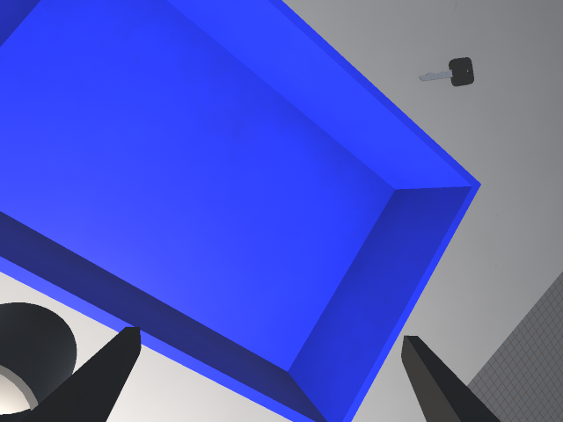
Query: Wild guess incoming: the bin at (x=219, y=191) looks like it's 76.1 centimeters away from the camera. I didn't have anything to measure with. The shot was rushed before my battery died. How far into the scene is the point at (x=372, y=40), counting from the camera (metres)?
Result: 0.289 m
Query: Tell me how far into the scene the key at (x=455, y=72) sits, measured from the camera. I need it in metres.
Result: 0.313 m
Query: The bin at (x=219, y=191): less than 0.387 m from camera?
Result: yep
